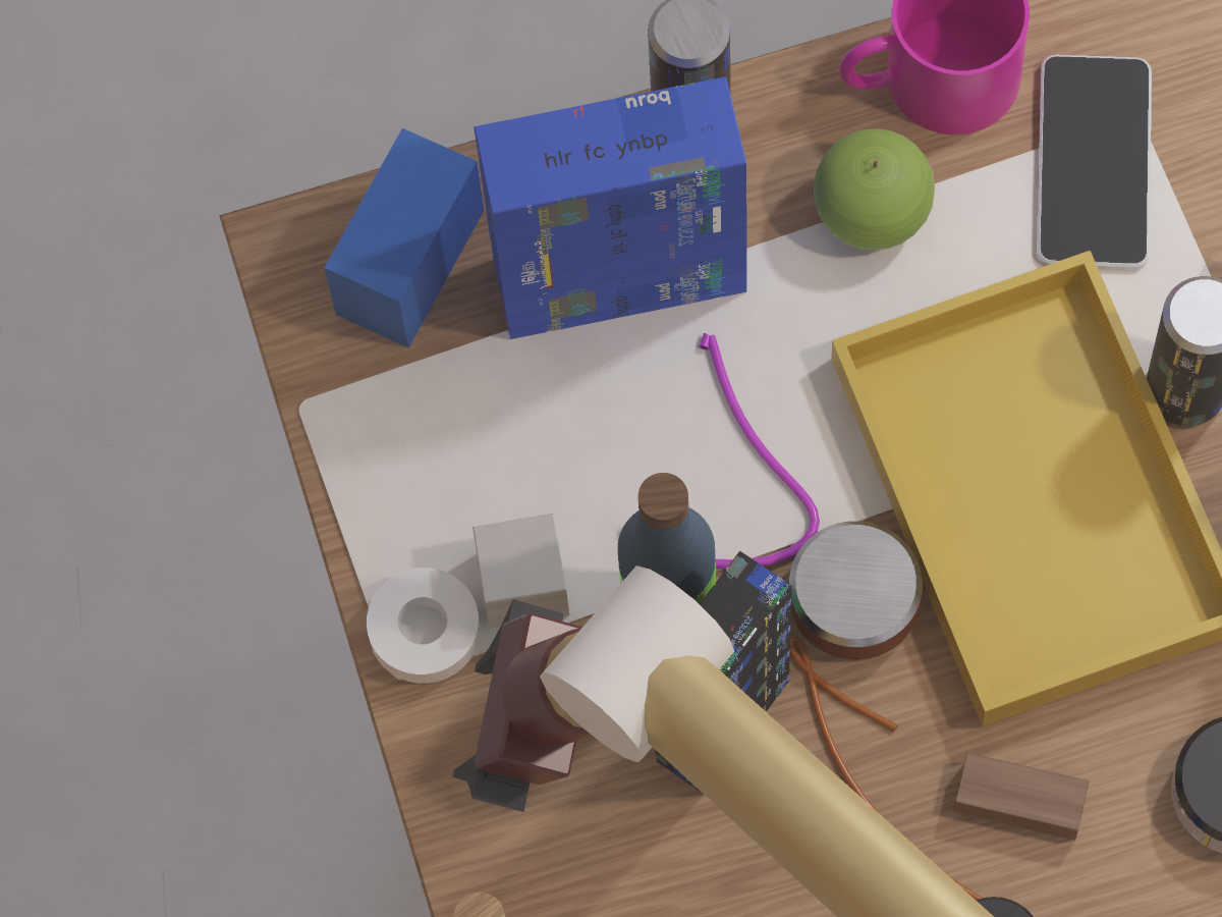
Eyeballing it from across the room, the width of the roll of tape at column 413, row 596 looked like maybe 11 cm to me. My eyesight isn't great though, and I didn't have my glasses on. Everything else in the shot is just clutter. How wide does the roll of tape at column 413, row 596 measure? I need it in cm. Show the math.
Distance from the camera ≈ 267.7 cm
Edge pixels: (368, 634), (478, 616)
Size in the image = sqrt((478 - 368)^2 + (634 - 616)^2) = 111 px
Focal length ≈ 4180 px
True size = distance from the camera * size in the image / focal length = 267.7 * 111 / 4180 = 7.1 cm
